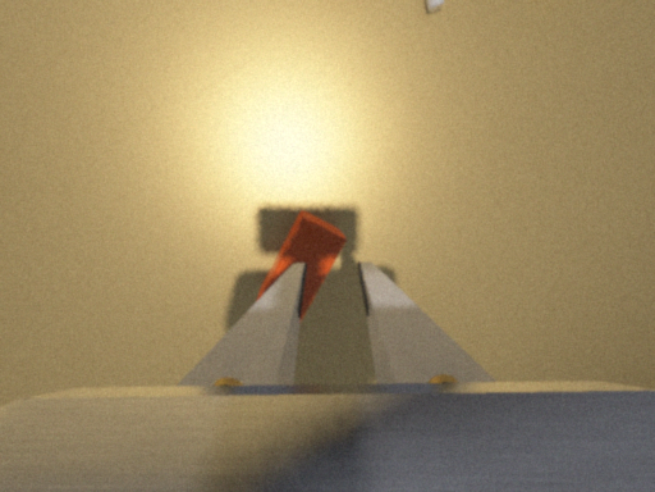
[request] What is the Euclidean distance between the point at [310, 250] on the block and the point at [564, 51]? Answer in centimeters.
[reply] 24
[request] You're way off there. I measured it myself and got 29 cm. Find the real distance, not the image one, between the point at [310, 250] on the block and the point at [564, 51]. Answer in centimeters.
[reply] 29
